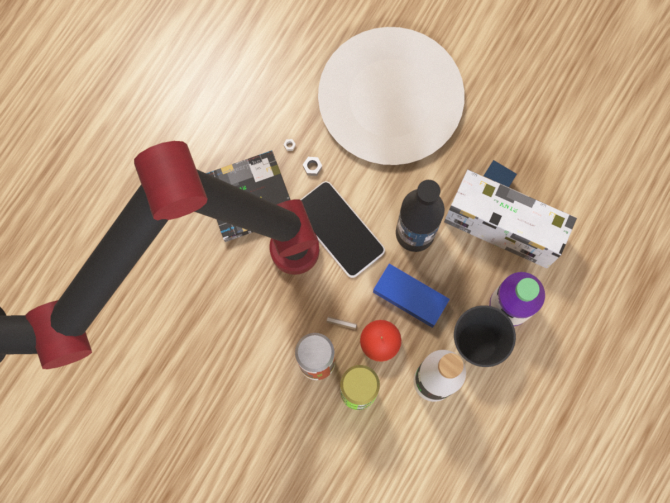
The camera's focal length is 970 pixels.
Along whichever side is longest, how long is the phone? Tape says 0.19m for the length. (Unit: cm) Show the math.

Physical size = 19.0 cm (your figure)
No estimate is needed, so the answer is 19.0 cm.
